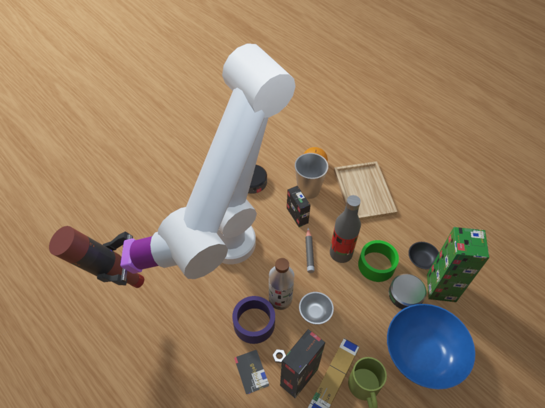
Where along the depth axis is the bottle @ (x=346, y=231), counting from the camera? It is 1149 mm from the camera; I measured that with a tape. 1149 mm
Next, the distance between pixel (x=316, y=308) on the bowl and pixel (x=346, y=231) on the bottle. 200 mm
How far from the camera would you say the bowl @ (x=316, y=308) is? 1189 mm
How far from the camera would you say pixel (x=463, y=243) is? 1042 mm
